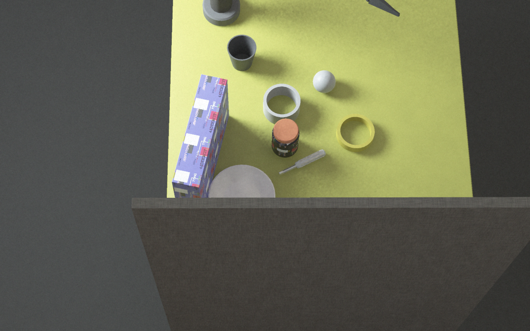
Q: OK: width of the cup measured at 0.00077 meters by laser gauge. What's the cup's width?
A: 0.00077 meters can't be right. It looks like about 0.07 meters.
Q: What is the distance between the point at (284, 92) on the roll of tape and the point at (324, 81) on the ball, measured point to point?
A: 0.1 meters
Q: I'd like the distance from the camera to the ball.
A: 2.5 meters
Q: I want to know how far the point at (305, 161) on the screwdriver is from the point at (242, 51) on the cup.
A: 0.34 meters
